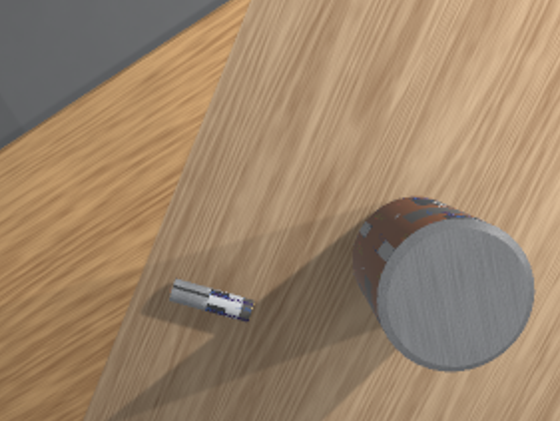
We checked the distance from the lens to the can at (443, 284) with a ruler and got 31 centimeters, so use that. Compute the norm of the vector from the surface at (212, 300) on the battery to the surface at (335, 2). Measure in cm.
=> Roughly 18.3 cm
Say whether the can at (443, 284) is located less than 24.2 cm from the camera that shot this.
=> No
